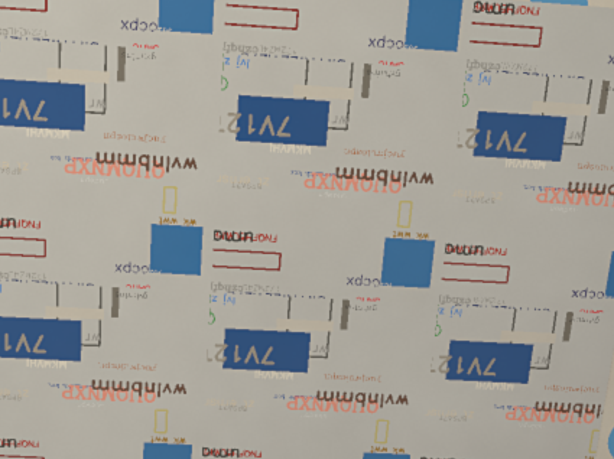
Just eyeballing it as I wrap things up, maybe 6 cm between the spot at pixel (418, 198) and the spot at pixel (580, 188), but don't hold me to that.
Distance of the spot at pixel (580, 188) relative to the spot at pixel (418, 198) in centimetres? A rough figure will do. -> 5 cm
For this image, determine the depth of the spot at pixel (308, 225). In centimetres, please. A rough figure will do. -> 22 cm
